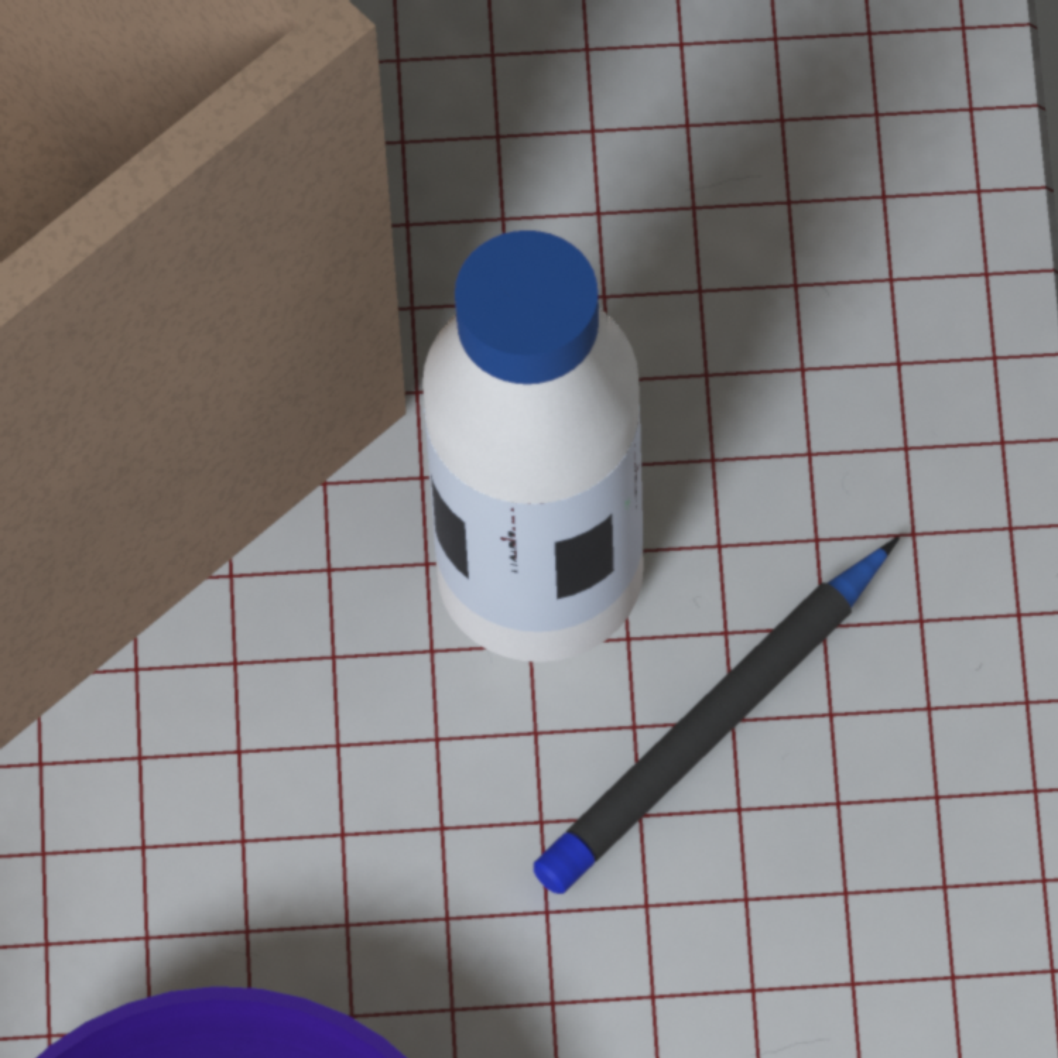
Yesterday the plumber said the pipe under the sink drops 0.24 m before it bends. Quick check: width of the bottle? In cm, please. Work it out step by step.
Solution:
Depth ≈ 172.4 cm
Endpoints: (429, 451), (640, 440)
Size in pixels = √((640 - 429)² + (451 - 440)²) = 211 px
Focal length ≈ 8050 px
True size = depth · size in pixels / focal length = 172.4 · 211 / 8050 = 4.5 cm
